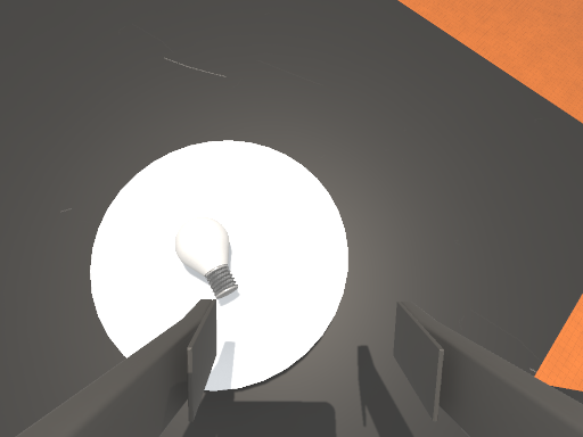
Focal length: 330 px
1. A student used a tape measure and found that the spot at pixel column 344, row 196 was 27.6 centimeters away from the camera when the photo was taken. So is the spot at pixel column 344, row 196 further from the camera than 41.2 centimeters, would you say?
no
